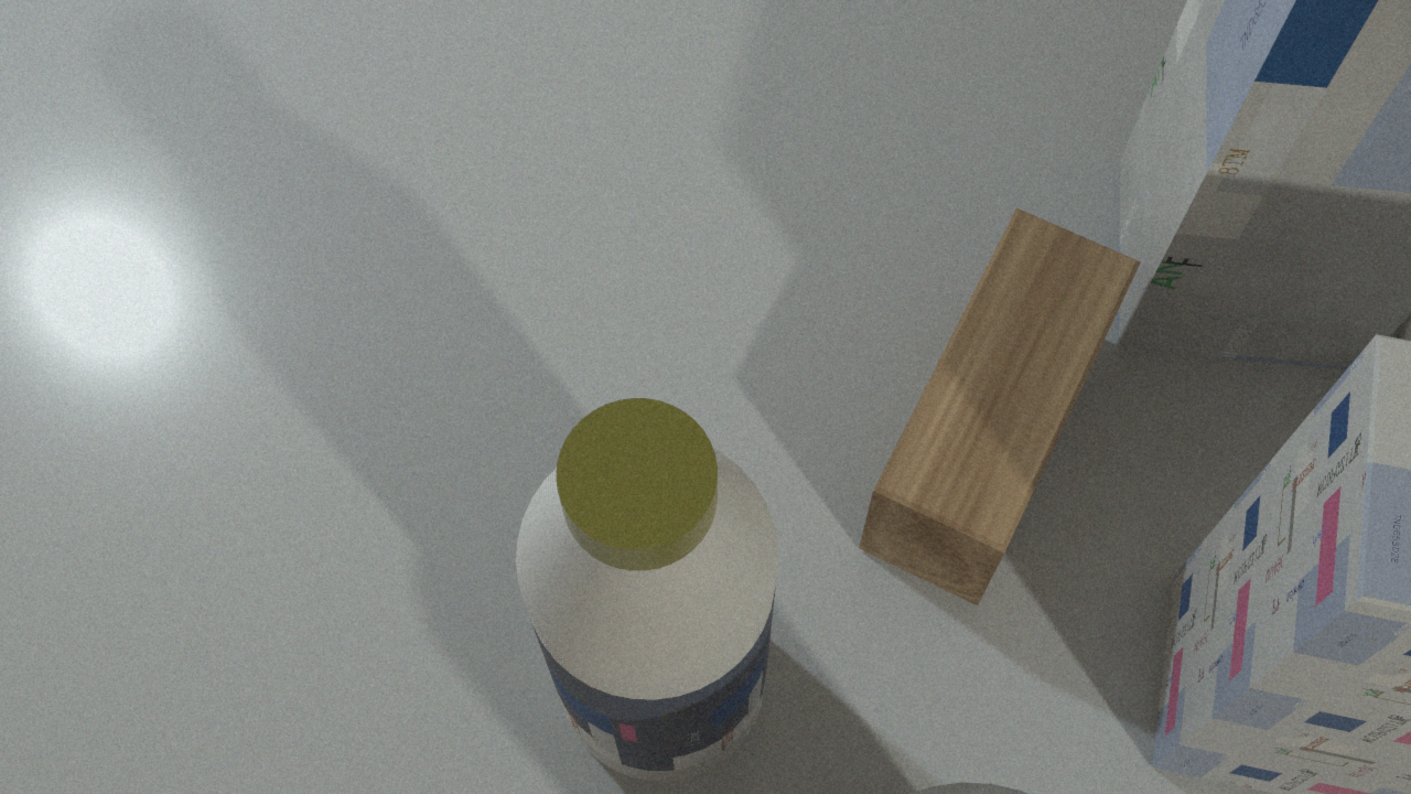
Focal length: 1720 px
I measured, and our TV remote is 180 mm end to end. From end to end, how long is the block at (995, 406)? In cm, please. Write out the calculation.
Depth ≈ 46.4 cm
Opposite edges: (913, 573), (1077, 234)
Apparent size = sqrt((1077 - 913)^2 + (573 - 234)^2) = 377 px
True size = depth * apparent size / focal length = 46.4 * 377 / 1720 = 10.2 cm
